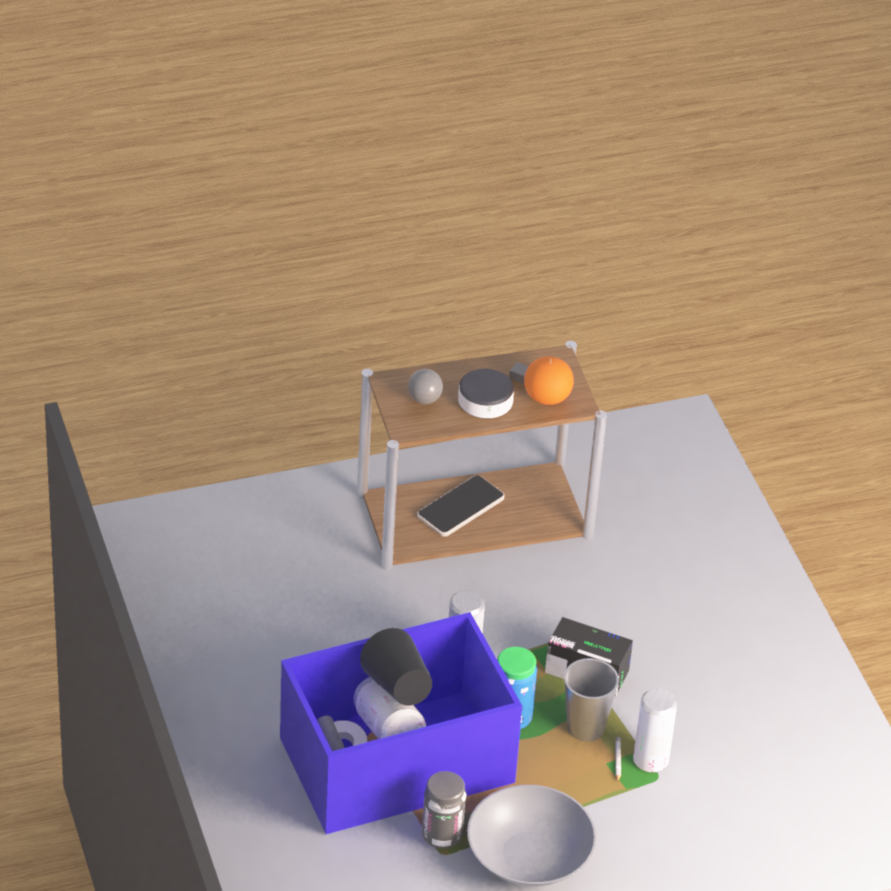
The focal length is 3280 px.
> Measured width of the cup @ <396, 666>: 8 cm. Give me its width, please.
8 cm
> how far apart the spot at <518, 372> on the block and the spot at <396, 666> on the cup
~63 cm
